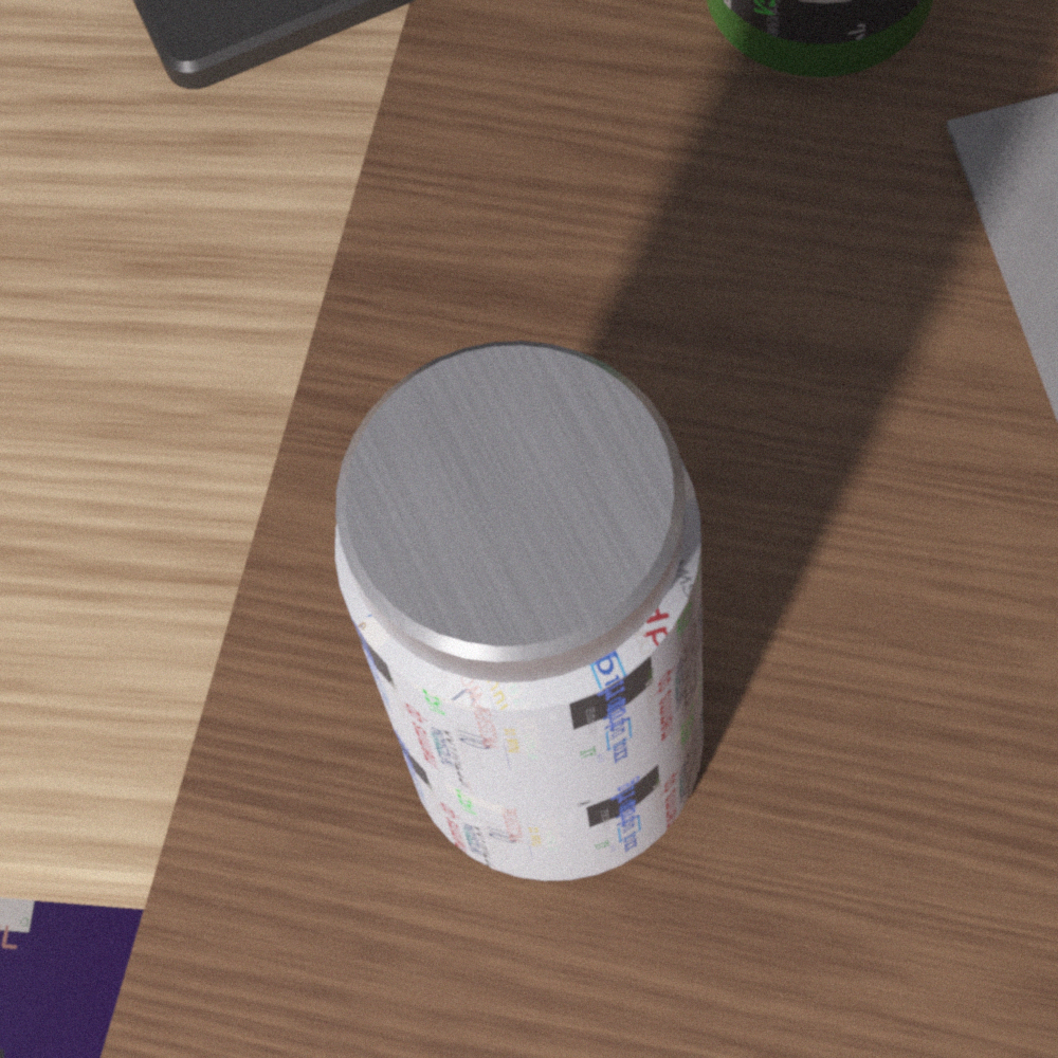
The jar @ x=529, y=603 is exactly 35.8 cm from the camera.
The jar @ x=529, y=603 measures 5.6 cm across.
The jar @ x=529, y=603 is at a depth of 35.8 cm.
